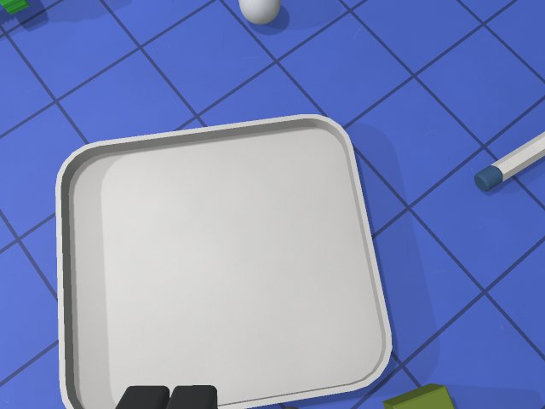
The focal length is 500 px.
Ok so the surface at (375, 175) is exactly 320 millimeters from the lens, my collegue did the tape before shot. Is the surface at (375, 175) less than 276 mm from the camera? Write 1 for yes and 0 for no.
0
